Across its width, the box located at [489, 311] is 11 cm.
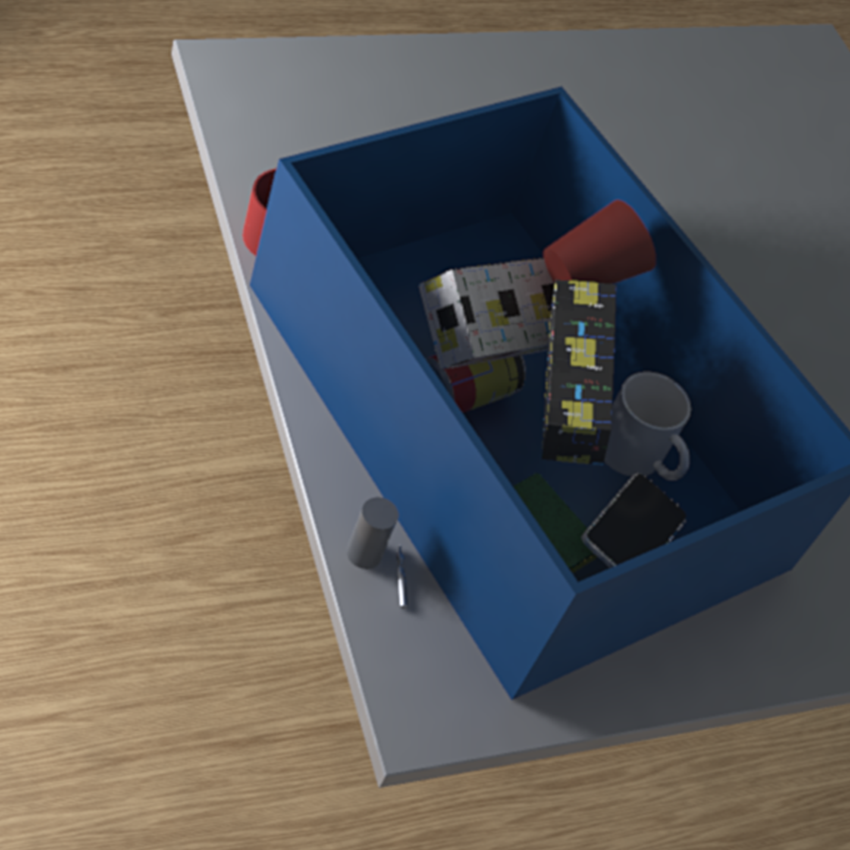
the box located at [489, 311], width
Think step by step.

Real span = 11.0 cm (your figure)
So the width is 11.0 cm.
